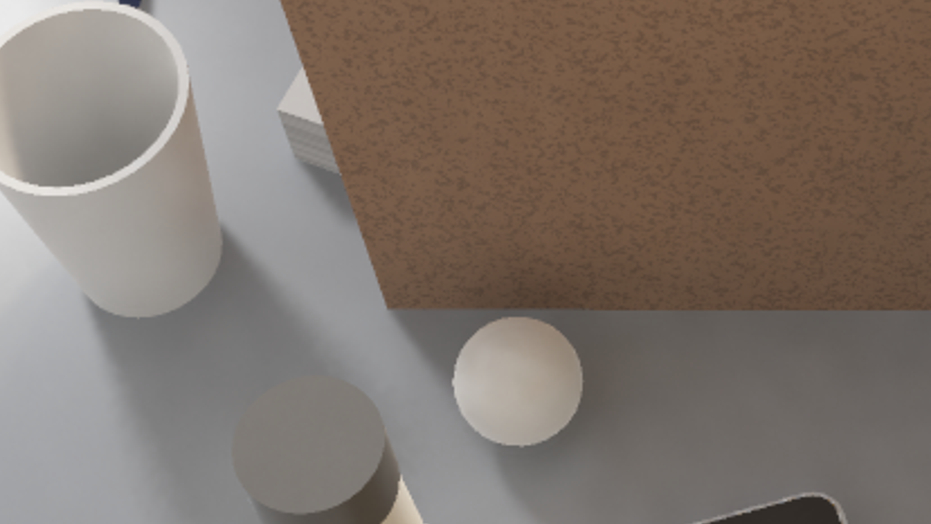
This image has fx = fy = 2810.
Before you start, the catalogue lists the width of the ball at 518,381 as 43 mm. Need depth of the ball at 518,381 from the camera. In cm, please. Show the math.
Physical size = 4.3 cm (given)
Edges: (455, 381), (581, 381)
Size in pixels = 581 - 455 = 126 px
Depth = focal length × physical size / size in pixels = 2810 × 4.3 / 126 = 95.9 cm
